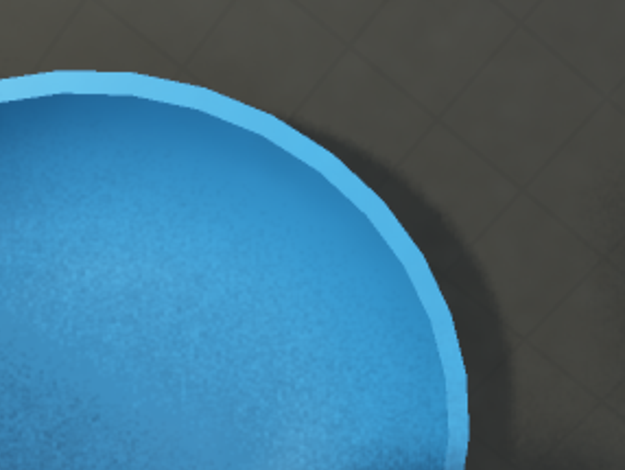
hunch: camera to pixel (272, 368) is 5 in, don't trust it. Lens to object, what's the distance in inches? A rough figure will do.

6

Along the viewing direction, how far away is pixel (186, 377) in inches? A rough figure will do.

6

